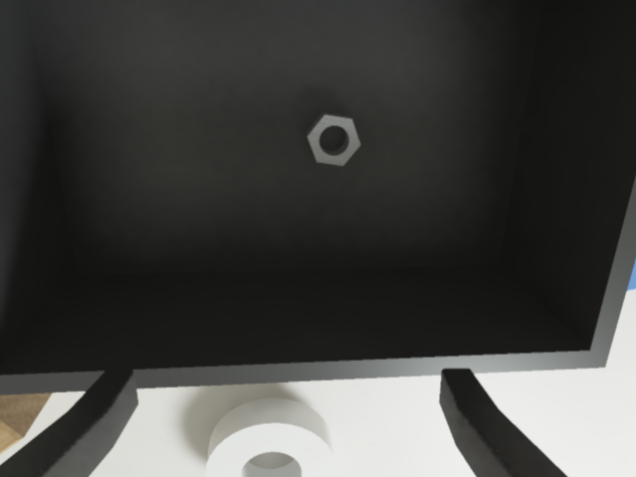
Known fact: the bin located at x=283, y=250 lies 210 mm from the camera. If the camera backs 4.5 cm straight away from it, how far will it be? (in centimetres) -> That comes to 25.5 cm.
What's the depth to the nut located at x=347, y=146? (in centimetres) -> 18.8 cm.
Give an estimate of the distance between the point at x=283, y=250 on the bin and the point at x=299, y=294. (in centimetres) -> I get 2.6 cm.
